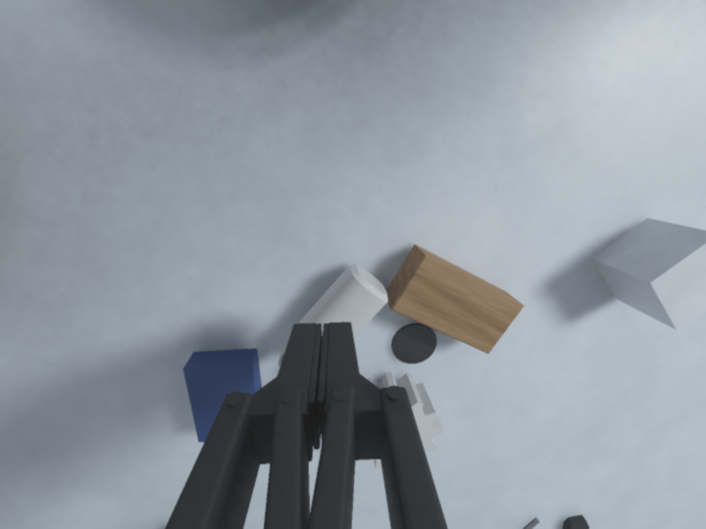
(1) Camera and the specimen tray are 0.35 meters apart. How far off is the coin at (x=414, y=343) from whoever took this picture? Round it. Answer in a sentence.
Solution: The coin at (x=414, y=343) has a depth from the camera of 0.18 meters.
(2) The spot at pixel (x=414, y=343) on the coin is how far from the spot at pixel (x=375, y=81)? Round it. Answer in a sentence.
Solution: Measured in 3D, the distance from the spot at pixel (x=414, y=343) on the coin to the spot at pixel (x=375, y=81) is 0.13 meters.
